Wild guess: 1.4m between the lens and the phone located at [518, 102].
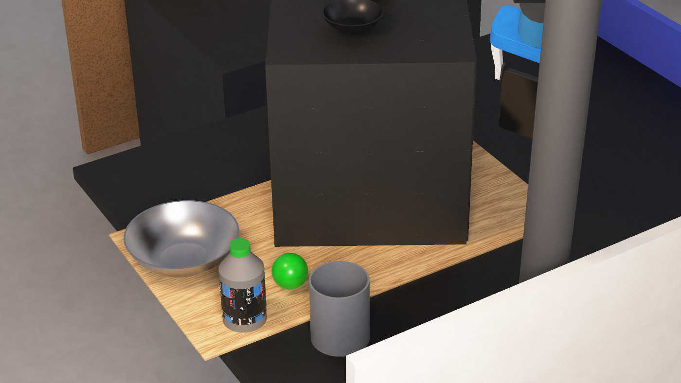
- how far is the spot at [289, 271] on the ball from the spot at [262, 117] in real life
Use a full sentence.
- Going straight from the spot at [289, 271] on the ball to the spot at [262, 117] covers 0.53m.
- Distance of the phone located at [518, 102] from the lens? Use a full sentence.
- Relative to the camera, the phone located at [518, 102] sits at a depth of 2.11m.
